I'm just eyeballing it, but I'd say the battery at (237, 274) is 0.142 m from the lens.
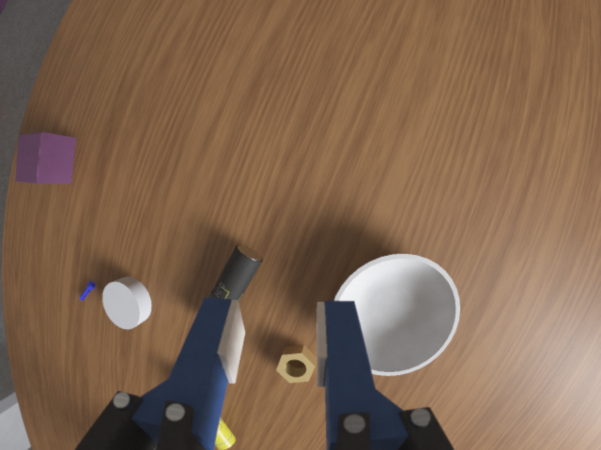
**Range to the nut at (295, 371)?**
Close to 0.213 m.

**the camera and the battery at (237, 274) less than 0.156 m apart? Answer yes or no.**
No

